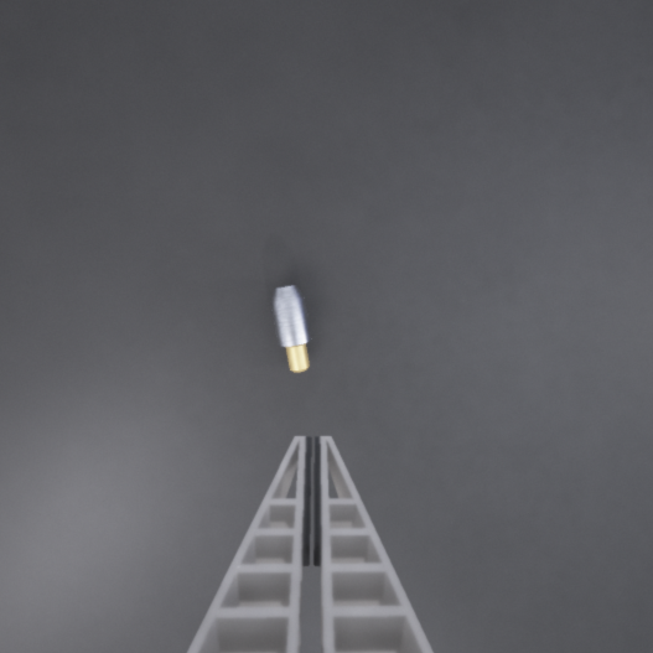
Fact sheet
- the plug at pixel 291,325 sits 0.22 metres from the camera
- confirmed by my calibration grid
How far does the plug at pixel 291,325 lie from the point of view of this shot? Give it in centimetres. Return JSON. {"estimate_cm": 22}
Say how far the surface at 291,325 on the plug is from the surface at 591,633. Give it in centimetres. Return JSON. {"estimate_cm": 29.4}
